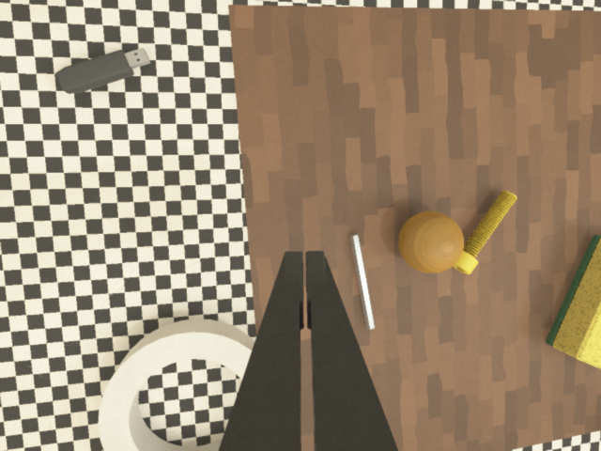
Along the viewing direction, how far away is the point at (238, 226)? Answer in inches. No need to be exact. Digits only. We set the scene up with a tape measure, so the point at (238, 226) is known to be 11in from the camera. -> 11
